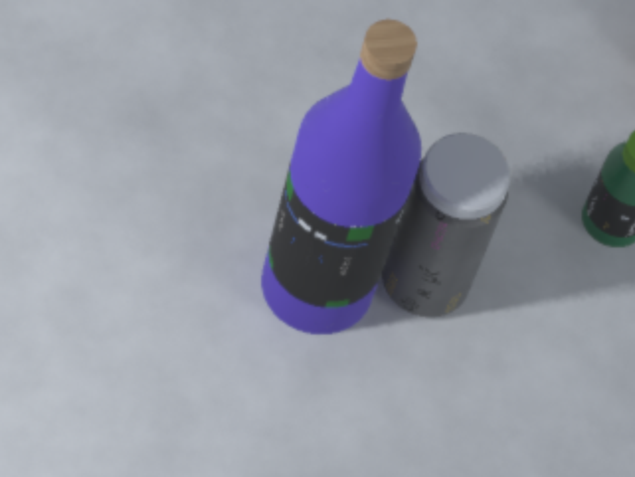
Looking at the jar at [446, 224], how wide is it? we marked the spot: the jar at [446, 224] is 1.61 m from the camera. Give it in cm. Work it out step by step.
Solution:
Depth ≈ 161.0 cm (given)
Edge pixels: (405, 210), (489, 240)
Span in the image = √((489 - 405)² + (240 - 210)²) = 89 px
Focal length ≈ 2550 px
Actual span = depth · span in the image / focal length = 161.0 · 89 / 2550 = 5.6 cm
